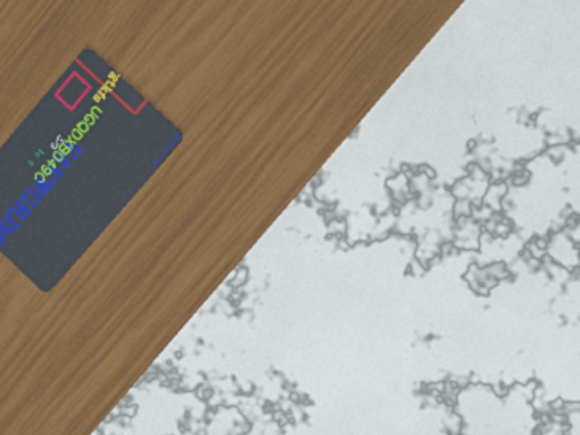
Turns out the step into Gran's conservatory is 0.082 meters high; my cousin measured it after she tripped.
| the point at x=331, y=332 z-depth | 0.445 meters |
